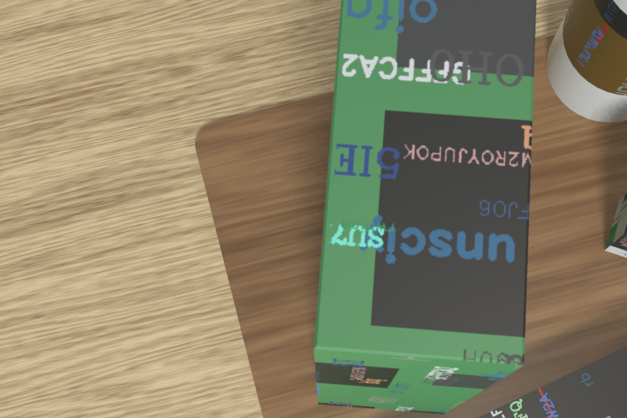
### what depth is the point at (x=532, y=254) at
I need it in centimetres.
~55.3 cm

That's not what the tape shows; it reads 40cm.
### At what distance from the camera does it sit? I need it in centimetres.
40 cm

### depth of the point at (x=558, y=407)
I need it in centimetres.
~37.5 cm

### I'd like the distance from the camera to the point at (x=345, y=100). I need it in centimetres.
~24.4 cm

